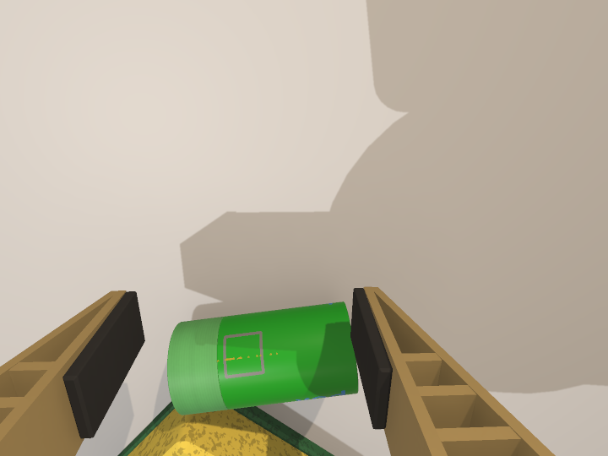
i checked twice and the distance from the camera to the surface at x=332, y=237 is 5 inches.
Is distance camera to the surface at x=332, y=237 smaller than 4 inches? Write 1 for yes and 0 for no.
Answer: 0
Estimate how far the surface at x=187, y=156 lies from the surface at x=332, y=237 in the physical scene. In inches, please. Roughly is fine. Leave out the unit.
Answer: 2
